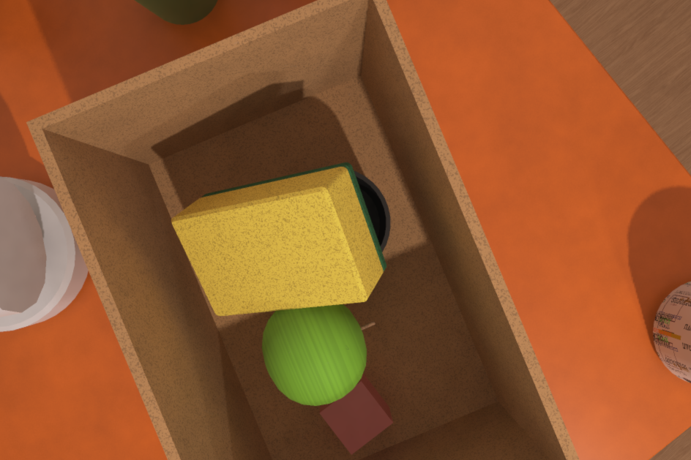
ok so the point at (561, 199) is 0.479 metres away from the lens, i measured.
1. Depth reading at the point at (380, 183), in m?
0.476 metres
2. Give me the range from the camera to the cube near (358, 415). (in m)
0.437 metres
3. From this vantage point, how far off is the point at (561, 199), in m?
0.479 metres
